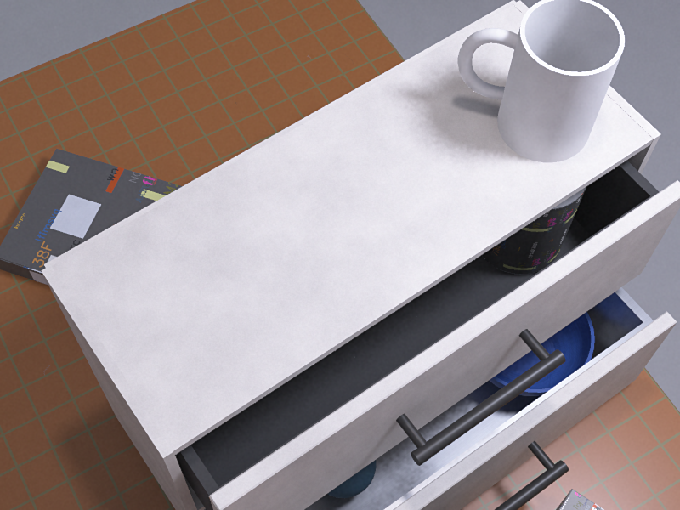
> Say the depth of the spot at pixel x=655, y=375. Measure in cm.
177.1 centimeters, roughly.
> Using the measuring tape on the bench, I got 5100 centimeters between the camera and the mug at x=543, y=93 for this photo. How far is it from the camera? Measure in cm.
5100 centimeters can't be right. It looks like about 66.7 centimeters.
